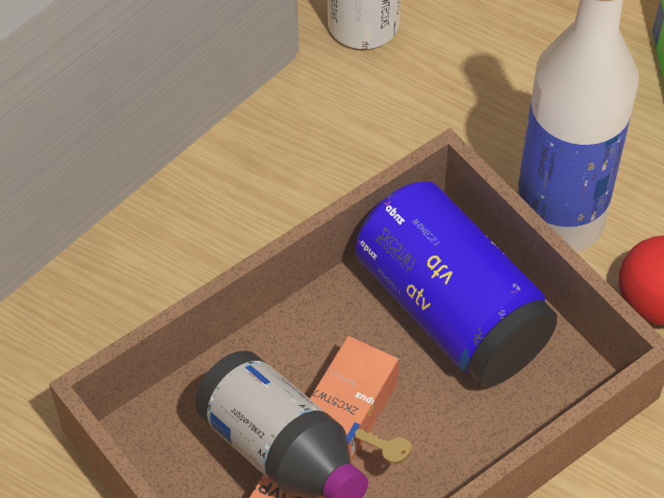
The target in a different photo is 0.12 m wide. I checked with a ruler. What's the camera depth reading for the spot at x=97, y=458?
1.26 m from the camera.
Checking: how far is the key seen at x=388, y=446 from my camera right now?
The key seen at x=388, y=446 sits about 1.25 m away.
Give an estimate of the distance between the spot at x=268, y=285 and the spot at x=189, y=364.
It's about 0.09 m.
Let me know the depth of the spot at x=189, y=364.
Approximately 1.35 m.
